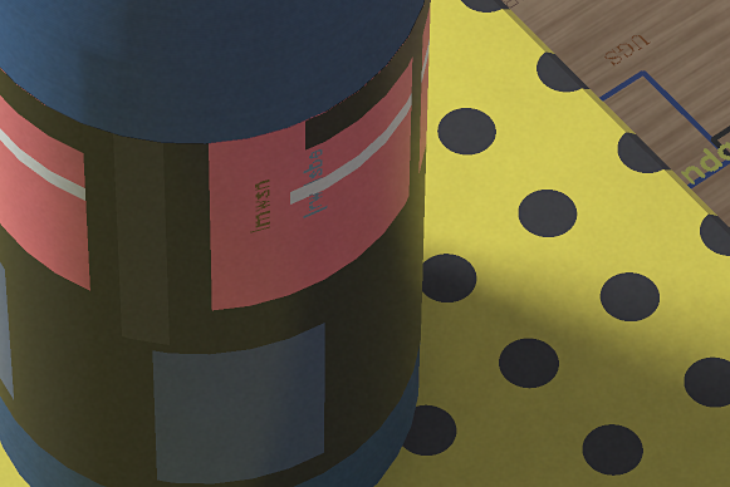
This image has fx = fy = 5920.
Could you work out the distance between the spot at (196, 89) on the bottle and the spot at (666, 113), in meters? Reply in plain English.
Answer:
From the spot at (196, 89) on the bottle to the spot at (666, 113) it is 1.113 m.
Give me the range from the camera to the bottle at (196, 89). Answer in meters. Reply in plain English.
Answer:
The distance between the lens and the bottle at (196, 89) is 0.792 m.
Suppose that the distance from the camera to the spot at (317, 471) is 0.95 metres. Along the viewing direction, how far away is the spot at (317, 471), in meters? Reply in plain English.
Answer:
Along the camera's viewing axis, the spot at (317, 471) is 0.95 m out.
